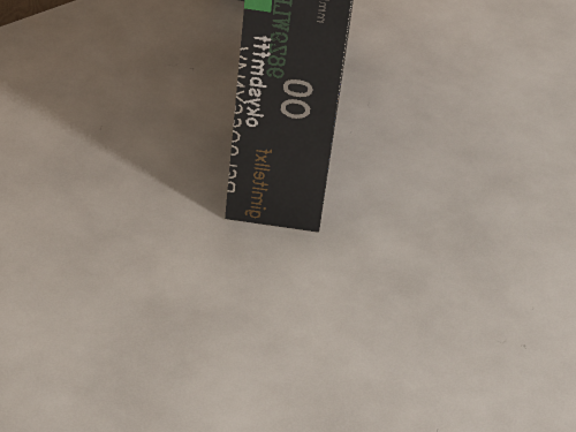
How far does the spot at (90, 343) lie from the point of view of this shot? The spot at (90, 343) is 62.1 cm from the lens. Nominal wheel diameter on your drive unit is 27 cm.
62.1 cm
